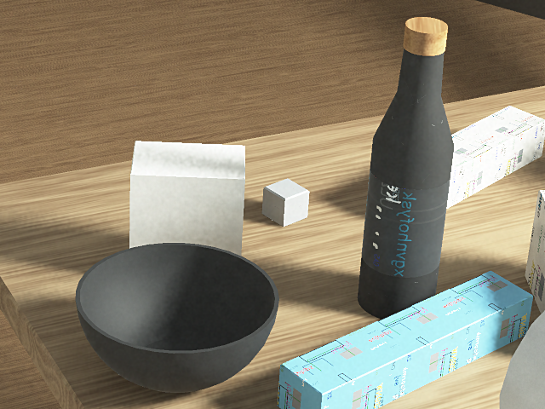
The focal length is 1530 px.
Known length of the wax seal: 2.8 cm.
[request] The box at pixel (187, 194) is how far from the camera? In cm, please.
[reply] 115.7 cm.
